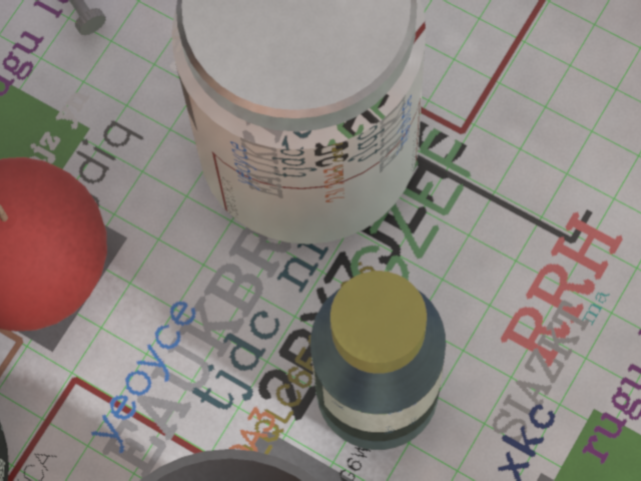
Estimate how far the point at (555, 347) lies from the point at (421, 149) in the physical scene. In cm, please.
~9.1 cm.

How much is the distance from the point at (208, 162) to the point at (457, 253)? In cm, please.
~10.1 cm.

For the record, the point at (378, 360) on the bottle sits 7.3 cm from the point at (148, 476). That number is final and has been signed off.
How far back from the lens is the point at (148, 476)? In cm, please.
~50.7 cm.

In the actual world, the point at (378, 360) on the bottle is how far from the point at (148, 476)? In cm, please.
7.3 cm.

